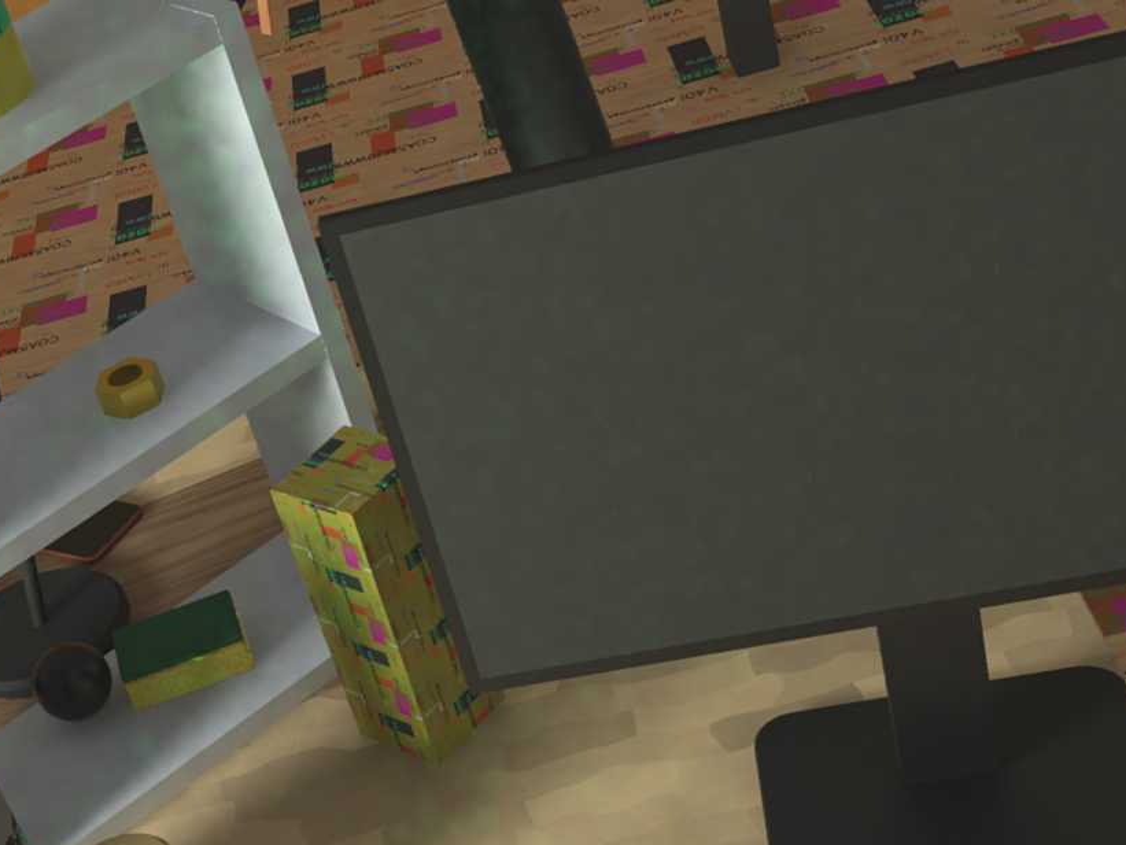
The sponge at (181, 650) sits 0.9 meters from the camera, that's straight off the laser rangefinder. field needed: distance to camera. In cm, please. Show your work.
Distance from the camera ≈ 90.0 cm (from the question)
Answer: 90.0 cm
